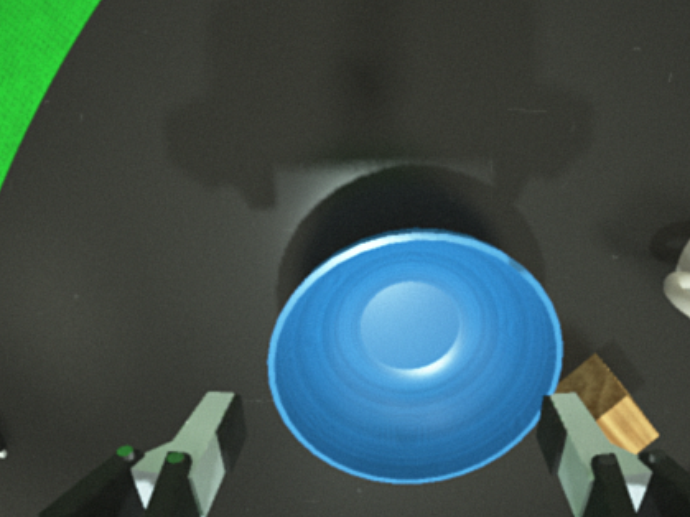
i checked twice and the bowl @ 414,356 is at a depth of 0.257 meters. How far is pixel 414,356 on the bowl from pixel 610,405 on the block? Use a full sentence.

Between pixel 414,356 on the bowl and pixel 610,405 on the block, the distance is 0.107 meters.

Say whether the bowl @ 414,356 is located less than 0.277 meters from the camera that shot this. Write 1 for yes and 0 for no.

1

